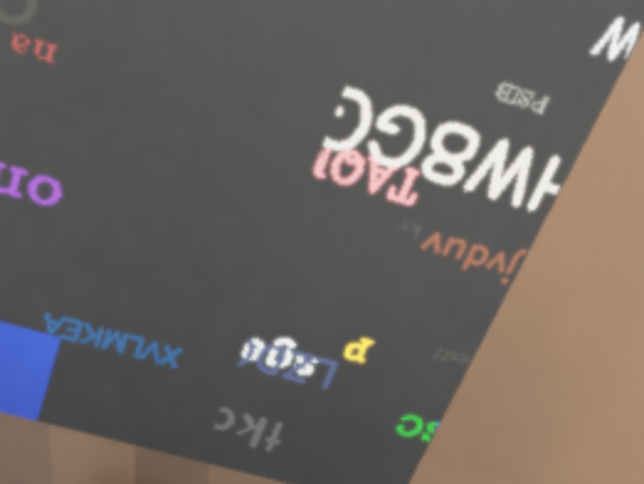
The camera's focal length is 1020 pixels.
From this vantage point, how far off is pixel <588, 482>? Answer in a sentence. Relative to the camera, pixel <588, 482> sits at a depth of 268mm.
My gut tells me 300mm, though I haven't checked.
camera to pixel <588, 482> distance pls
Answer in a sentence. Pixel <588, 482> has a depth from the camera of 268mm.
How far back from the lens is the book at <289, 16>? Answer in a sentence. The distance between the lens and the book at <289, 16> is 183mm.
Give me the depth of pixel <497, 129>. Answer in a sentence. Pixel <497, 129> sits 195mm from the camera.
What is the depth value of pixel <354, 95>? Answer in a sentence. Seen from the camera, pixel <354, 95> lies at a depth of 190mm.
